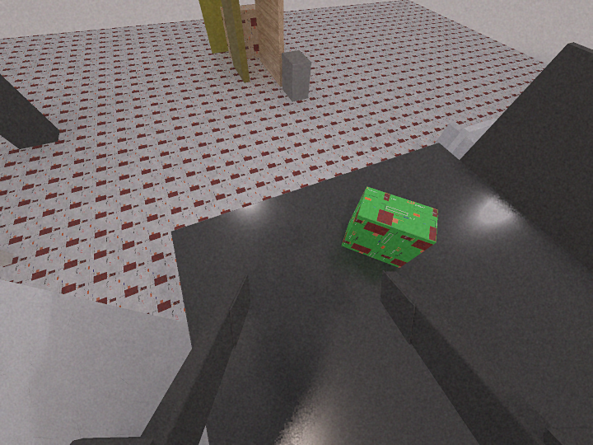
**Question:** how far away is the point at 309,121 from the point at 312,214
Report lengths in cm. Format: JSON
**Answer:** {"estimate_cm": 191.3}

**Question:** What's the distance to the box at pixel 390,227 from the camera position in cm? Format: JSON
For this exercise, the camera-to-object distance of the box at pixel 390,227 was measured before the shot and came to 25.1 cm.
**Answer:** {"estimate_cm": 25.1}

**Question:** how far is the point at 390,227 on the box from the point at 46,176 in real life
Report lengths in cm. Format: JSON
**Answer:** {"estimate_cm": 237}

